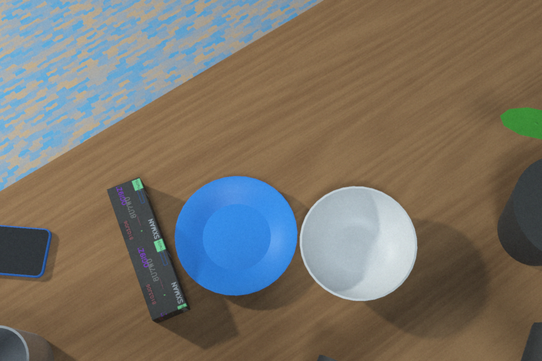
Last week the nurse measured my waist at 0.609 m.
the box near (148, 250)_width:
0.052 m.
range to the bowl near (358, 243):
0.913 m.
